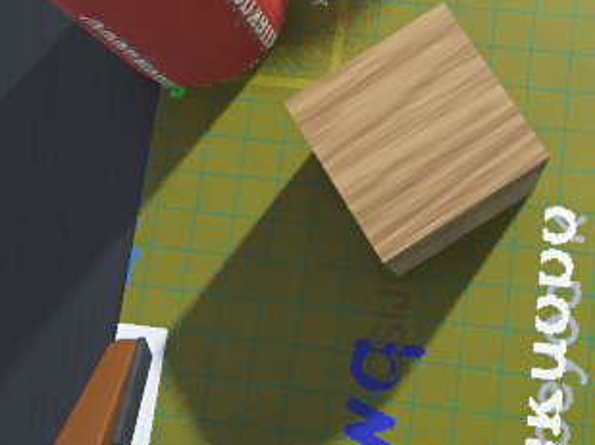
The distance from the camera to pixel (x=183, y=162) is 23.2 centimeters.
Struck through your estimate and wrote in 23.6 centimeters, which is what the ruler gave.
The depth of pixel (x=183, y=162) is 23.6 centimeters.
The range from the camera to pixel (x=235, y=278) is 22.8 centimeters.
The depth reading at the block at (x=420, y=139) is 17.9 centimeters.
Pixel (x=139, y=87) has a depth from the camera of 24.3 centimeters.
